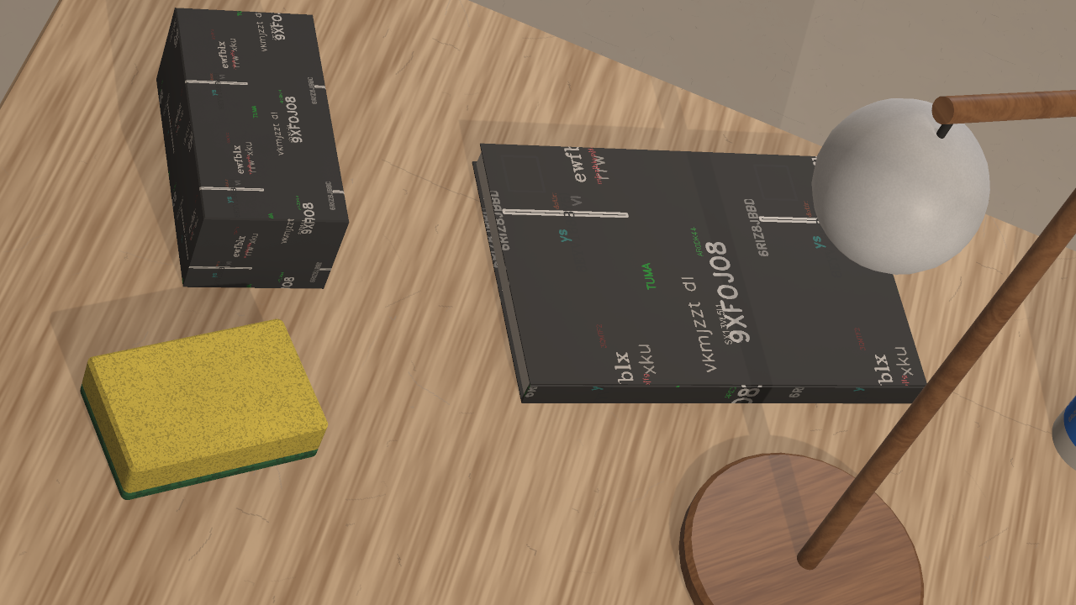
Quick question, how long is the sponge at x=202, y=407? 4.2 inches.
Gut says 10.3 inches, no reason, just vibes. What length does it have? 4.2 inches.
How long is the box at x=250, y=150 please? 5.9 inches.
